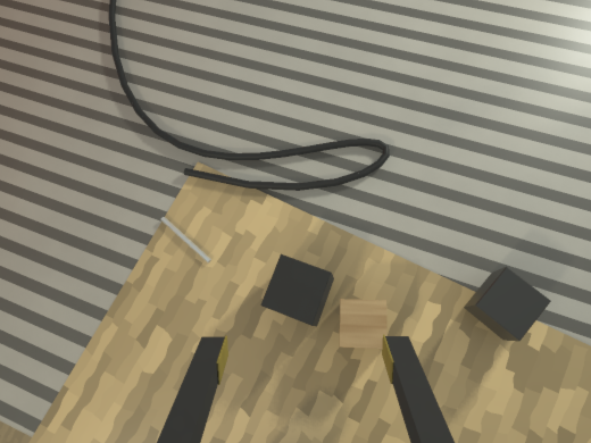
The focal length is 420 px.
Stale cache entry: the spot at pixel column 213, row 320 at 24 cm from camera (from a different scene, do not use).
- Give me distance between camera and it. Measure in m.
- 0.309 m
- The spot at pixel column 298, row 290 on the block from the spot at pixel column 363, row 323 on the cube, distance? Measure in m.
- 0.045 m
